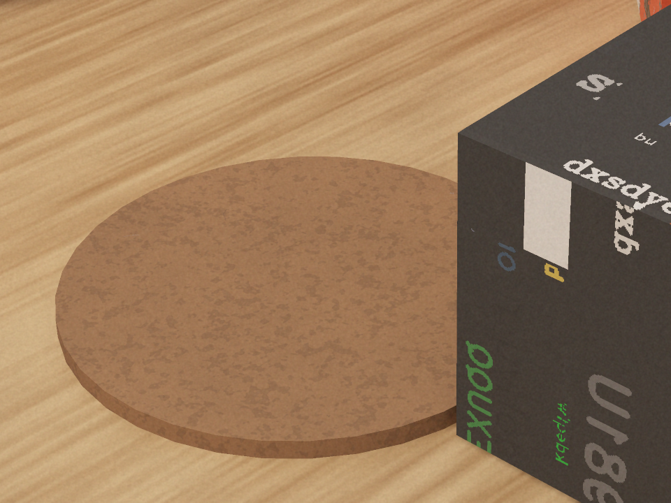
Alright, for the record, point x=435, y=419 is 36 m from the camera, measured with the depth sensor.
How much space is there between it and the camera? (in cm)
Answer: About 36 cm, going by the photo. Is 36 m a typo?
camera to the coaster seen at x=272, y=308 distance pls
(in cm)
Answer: 38.8 cm.
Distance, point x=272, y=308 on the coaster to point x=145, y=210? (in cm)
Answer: 4.5 cm.
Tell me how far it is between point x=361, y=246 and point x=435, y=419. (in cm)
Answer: 5.6 cm.
